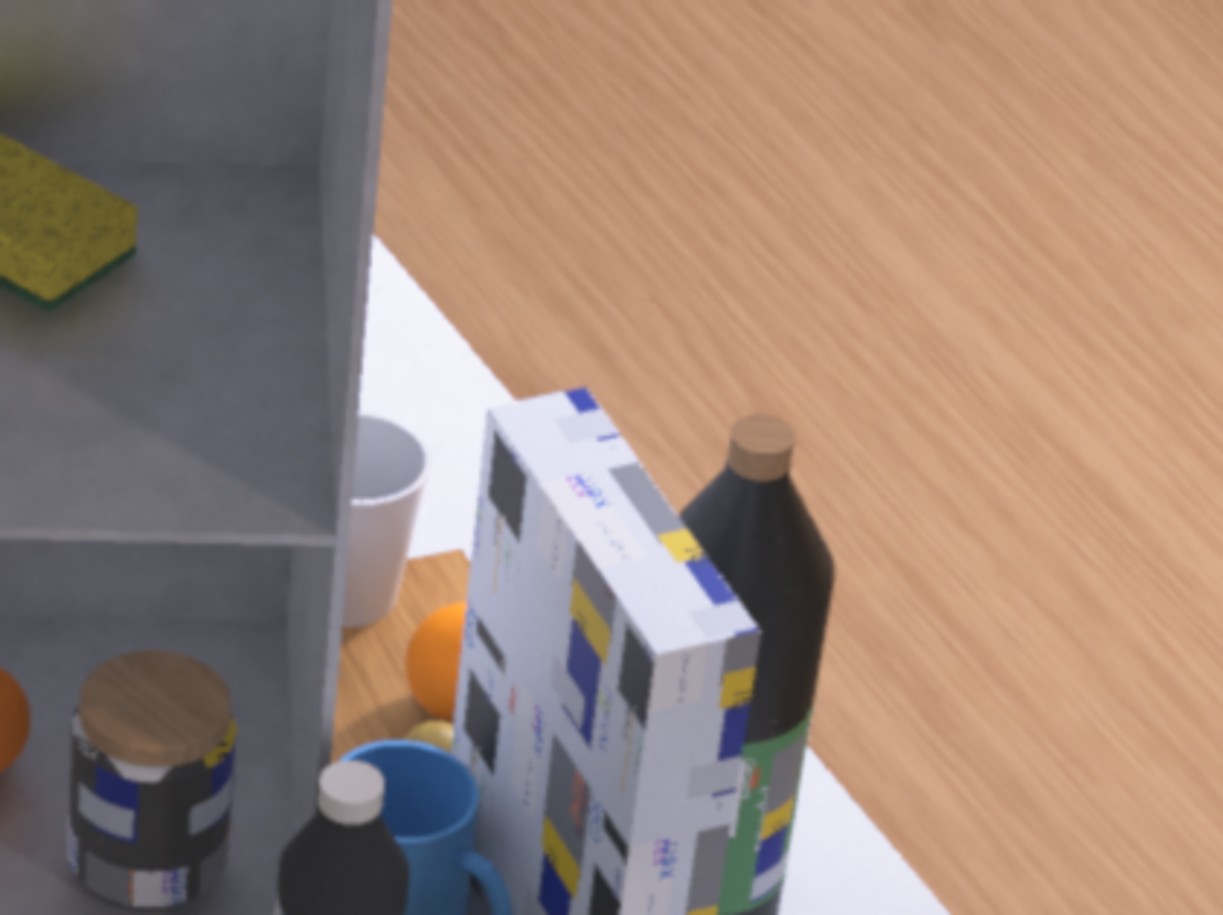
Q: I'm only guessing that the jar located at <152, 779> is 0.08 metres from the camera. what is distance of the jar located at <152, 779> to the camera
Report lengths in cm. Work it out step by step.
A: True size ≈ 8.0 cm
Endpoints: (70, 775), (229, 781)
Apparent size = √((229 - 70)² + (781 - 775)²) = 159 px
Focal length ≈ 5080 px
Depth = focal length × true size / apparent size = 5080 × 8.0 / 159 = 255.6 cm
